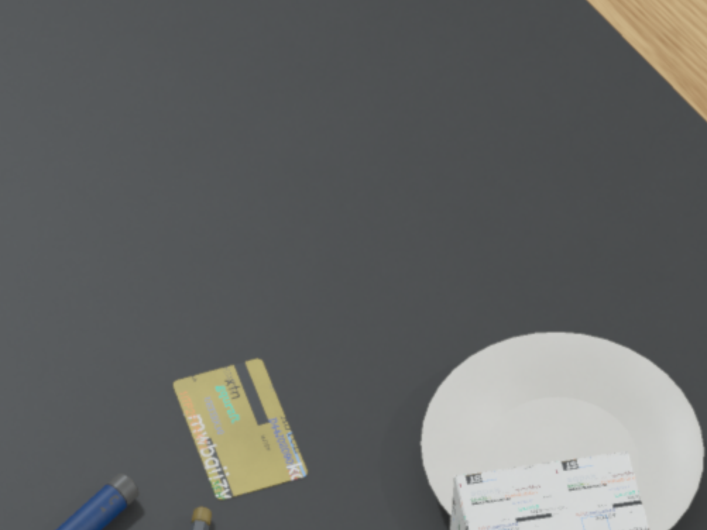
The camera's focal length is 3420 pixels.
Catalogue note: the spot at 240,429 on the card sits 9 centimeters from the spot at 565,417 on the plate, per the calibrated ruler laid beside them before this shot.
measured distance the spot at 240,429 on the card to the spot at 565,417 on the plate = 9 centimeters
